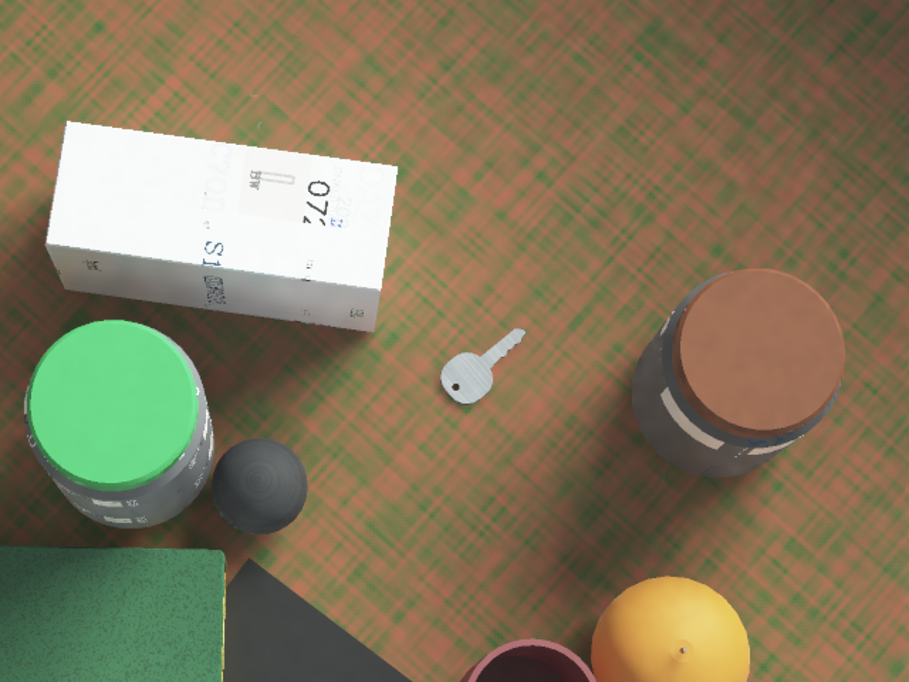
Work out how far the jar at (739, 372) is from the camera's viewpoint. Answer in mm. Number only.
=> 1051
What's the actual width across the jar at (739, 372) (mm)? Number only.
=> 82
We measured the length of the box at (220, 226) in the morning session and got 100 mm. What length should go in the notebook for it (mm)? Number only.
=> 100
